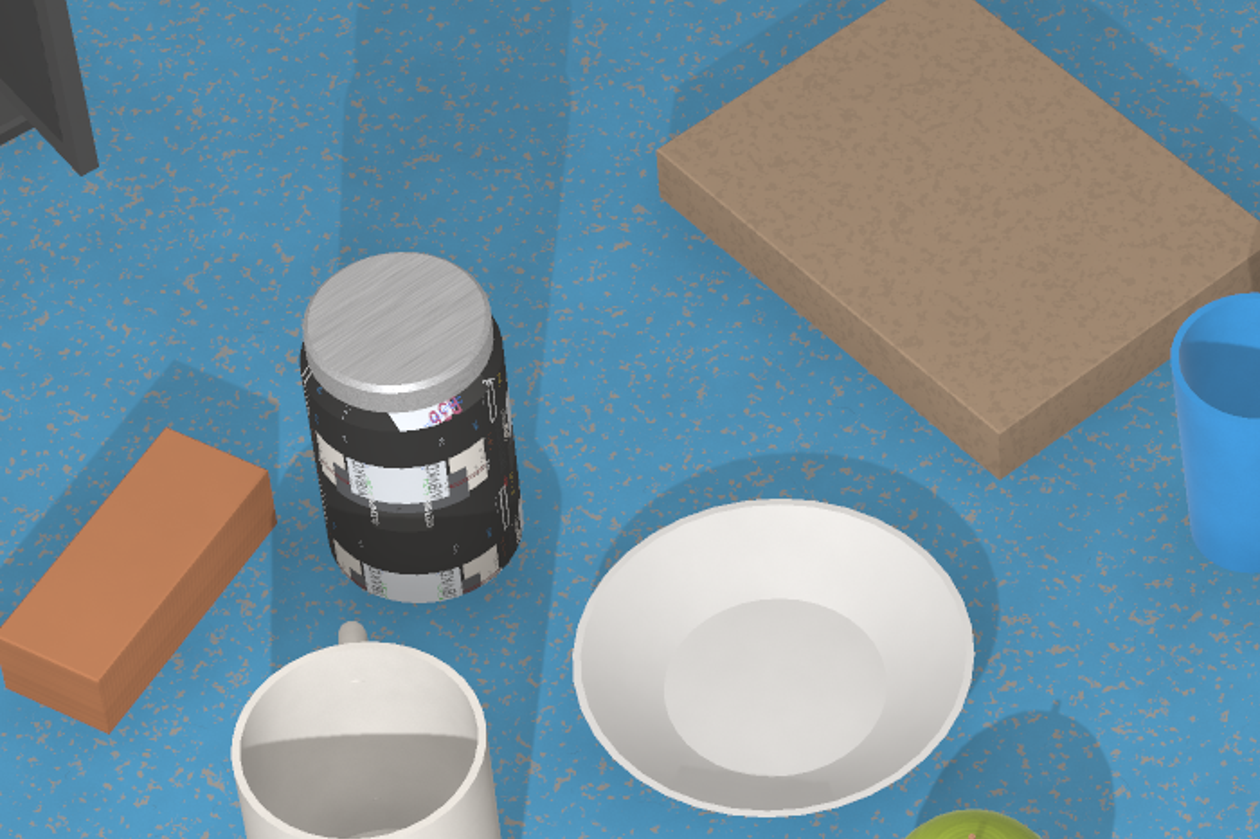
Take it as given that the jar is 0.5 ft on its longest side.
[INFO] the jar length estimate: 0.5 ft
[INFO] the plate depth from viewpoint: 7.1 ft
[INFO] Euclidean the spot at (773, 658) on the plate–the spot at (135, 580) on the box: 0.9 ft
